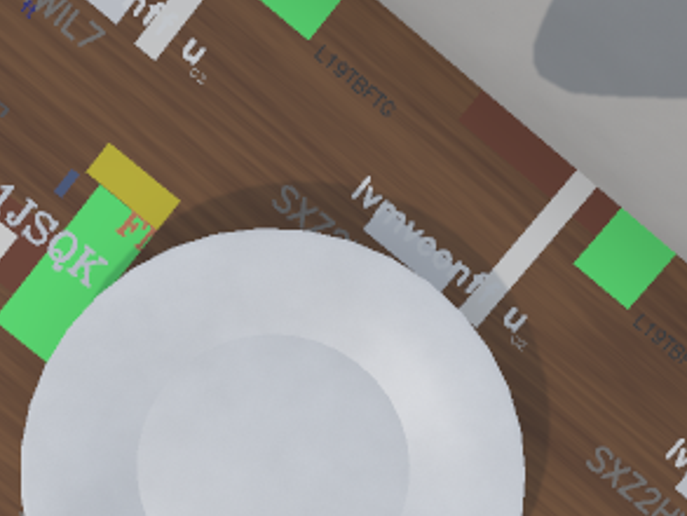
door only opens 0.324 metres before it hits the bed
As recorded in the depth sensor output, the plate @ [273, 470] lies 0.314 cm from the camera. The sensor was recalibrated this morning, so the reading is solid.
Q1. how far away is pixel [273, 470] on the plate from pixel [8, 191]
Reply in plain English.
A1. Approximately 0.164 metres.

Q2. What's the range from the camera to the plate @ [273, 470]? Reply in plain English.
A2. Roughly 0.314 metres. The 0.314 cm figure must have the wrong number or unit.

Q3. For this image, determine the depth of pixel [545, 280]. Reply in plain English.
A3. About 0.323 metres from the camera.

